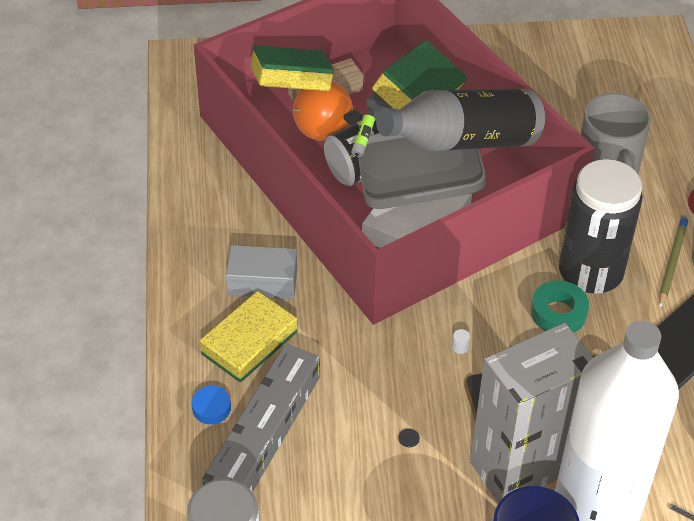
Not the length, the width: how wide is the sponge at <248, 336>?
I'd put it at 7 cm.
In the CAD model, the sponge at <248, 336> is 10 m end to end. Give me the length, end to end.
I think there's been a mix-up: it looks like 10 cm, not 10 m.
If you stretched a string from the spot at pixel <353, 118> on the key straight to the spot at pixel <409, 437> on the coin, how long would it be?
Close to 42 cm.
